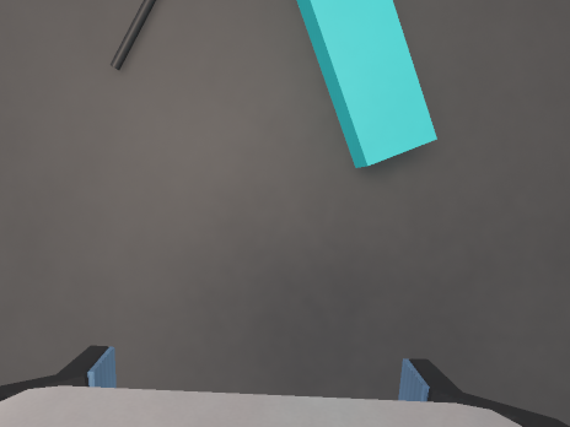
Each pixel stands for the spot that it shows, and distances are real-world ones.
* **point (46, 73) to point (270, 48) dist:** 152mm
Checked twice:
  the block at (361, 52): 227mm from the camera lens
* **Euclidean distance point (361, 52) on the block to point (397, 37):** 21mm
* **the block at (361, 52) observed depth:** 227mm
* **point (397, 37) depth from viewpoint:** 227mm
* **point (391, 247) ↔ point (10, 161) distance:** 273mm
